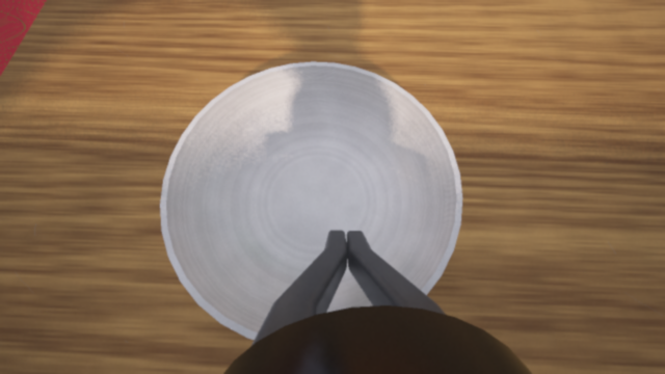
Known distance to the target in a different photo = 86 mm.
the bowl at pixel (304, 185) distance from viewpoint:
173 mm
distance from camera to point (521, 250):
161 mm
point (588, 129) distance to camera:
191 mm
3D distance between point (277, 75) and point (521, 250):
199 mm
